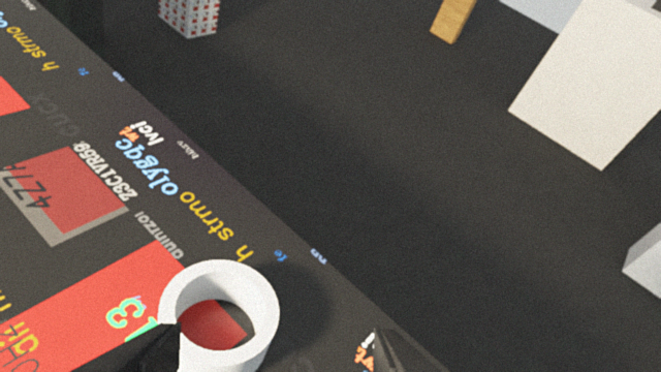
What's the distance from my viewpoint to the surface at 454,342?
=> 55.6 inches, roughly.
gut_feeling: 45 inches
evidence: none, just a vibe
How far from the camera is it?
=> 55.6 inches or so.
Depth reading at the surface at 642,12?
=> Maybe 83.1 inches.
